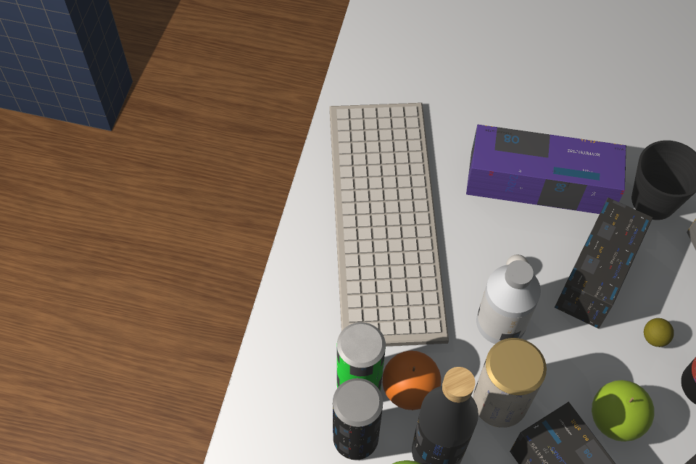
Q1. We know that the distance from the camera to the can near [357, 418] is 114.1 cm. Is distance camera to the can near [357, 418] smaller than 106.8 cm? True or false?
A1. False

